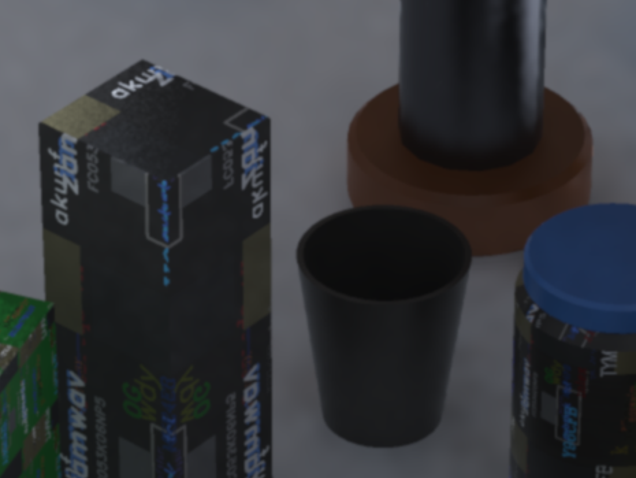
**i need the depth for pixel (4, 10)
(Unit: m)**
The camera is 2.35m from pixel (4, 10).

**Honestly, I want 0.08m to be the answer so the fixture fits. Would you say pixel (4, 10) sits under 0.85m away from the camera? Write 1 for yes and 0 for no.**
0

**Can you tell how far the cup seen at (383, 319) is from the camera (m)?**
Looks like 1.99m.

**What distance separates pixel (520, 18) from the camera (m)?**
Close to 2.12m.

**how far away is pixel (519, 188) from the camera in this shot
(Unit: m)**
Close to 2.15m.

